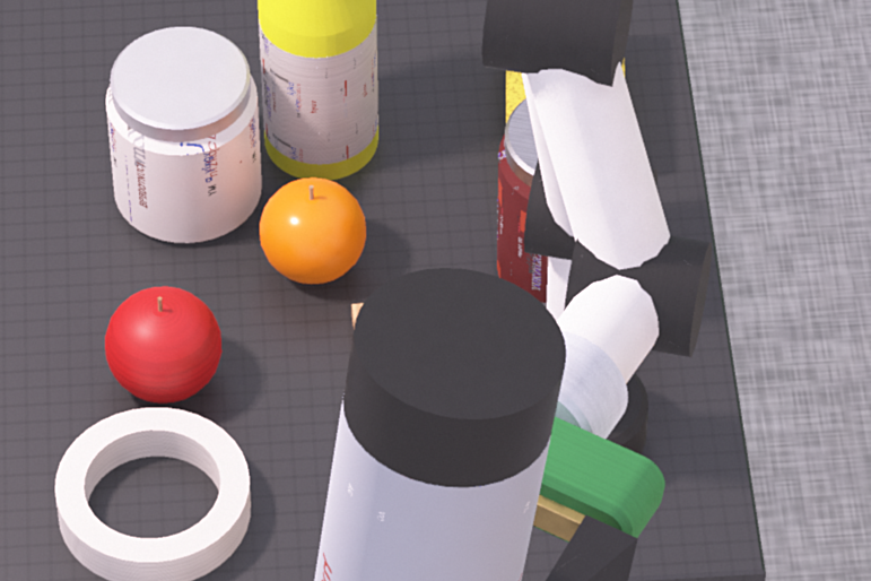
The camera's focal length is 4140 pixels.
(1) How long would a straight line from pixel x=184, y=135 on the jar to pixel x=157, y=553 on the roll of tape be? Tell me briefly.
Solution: About 25 cm apart.
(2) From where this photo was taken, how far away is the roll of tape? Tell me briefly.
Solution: 226 cm or so.
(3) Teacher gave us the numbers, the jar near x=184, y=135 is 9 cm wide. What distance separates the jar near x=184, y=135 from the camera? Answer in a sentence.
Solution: The camera is 247 cm from the jar near x=184, y=135.
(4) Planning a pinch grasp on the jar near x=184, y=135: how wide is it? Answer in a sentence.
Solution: It's 9 cm.
